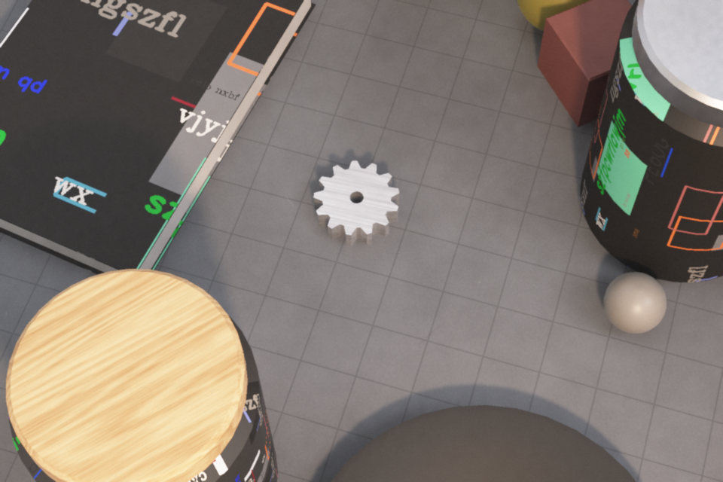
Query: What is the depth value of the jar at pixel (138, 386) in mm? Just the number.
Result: 440
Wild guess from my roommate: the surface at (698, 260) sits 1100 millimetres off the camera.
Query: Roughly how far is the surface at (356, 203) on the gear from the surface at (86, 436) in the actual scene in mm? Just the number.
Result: 208
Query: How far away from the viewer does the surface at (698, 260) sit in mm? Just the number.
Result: 565
